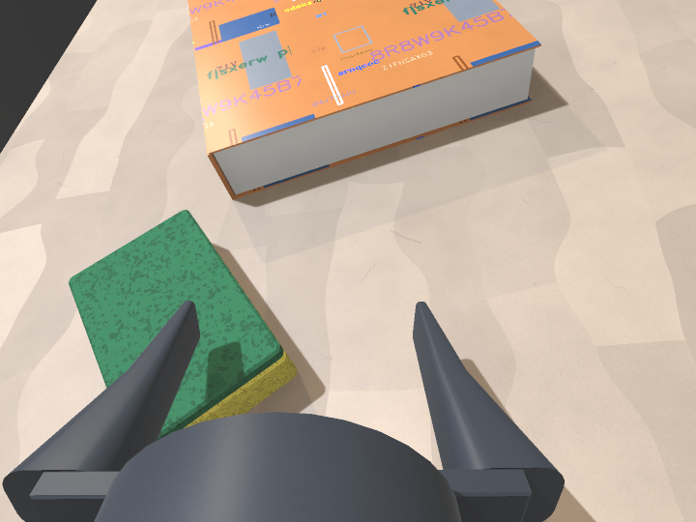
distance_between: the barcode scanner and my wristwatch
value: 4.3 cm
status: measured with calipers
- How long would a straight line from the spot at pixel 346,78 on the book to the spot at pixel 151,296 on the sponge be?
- roughly 13.8 cm
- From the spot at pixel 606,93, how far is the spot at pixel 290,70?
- roughly 16.3 cm
